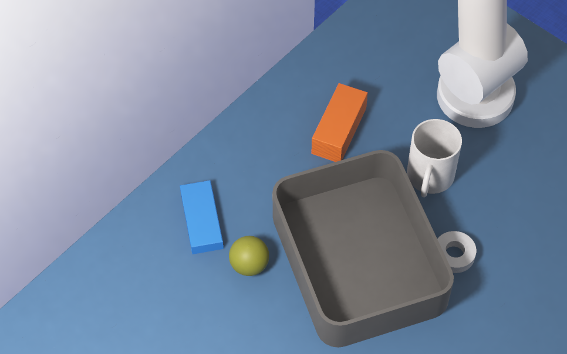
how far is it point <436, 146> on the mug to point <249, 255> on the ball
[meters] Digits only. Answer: 0.4
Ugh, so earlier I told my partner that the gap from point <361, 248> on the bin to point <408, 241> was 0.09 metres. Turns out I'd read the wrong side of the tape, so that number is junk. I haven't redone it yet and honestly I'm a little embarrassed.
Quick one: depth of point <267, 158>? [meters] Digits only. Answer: 2.24
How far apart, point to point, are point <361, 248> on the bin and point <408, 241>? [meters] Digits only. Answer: 0.08
